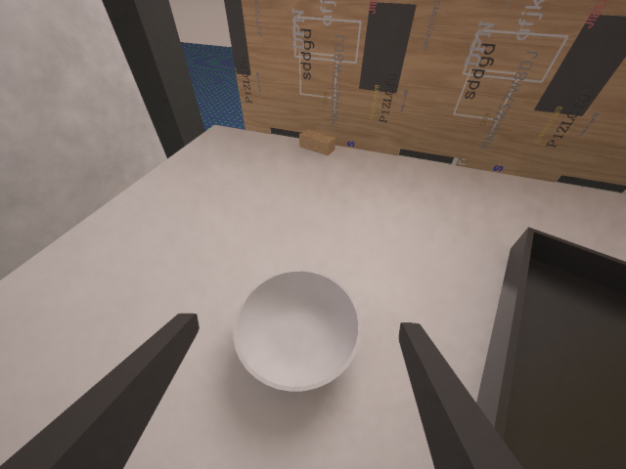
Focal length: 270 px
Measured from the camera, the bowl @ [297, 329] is 25.2 centimeters away.
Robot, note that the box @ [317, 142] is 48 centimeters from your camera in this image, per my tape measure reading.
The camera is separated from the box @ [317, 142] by 48 centimeters.
